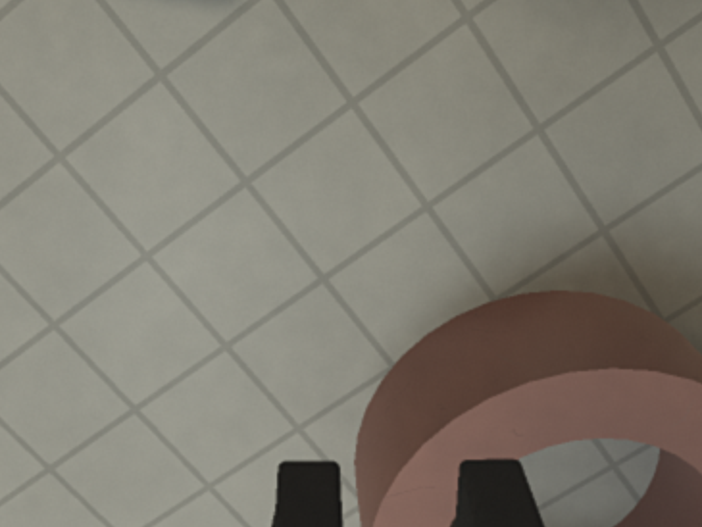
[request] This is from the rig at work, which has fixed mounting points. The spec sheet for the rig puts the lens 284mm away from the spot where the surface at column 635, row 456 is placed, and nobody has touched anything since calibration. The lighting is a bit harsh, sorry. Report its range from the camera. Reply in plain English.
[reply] The depth is 284mm.
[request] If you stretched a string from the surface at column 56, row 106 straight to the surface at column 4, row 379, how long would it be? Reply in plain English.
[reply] Straight line: 84mm.
